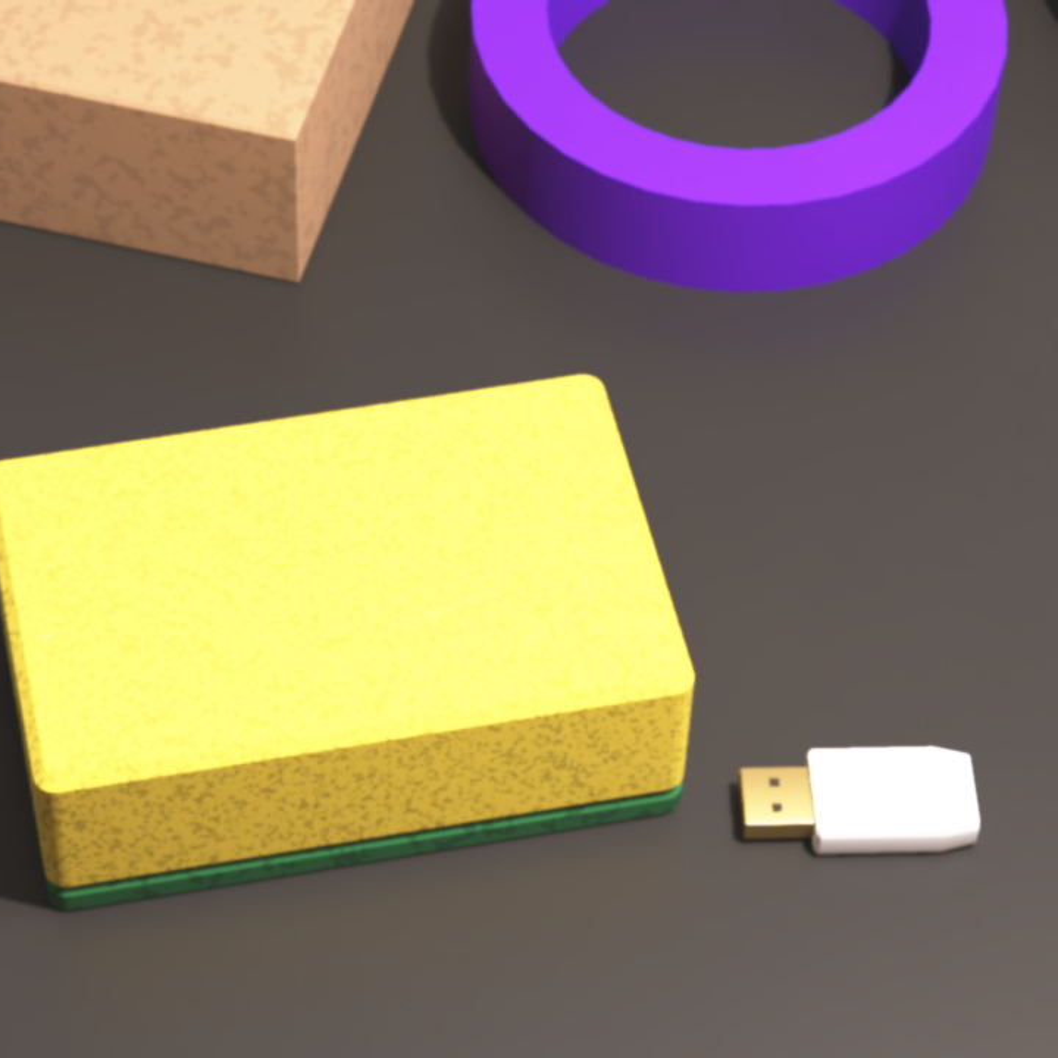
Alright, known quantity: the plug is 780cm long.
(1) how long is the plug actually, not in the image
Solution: It looks closer to 4cm, so I'd double-check that 780cm.
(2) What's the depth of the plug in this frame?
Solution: 64cm
